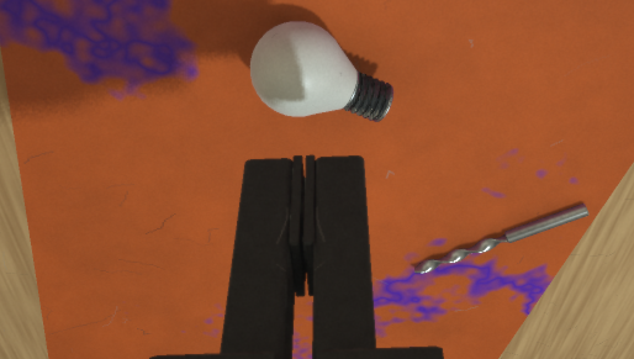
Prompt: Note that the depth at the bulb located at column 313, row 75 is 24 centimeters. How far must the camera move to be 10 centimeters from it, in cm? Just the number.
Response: 14

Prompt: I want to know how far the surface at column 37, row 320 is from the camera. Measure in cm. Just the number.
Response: 40.7

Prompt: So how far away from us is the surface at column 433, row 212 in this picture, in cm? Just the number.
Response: 34.5

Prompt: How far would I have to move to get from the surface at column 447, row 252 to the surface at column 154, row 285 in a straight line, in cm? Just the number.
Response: 16.5

